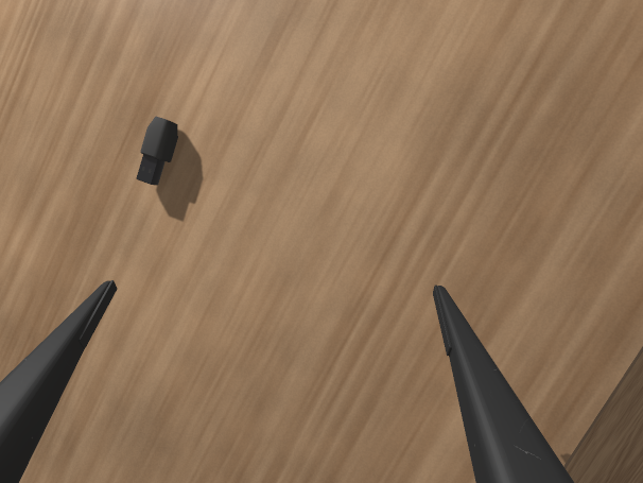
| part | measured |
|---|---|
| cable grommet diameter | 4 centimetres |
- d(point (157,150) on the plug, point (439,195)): 12 centimetres
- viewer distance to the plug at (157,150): 19 centimetres
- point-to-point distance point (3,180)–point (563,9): 27 centimetres
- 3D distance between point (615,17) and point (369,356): 16 centimetres
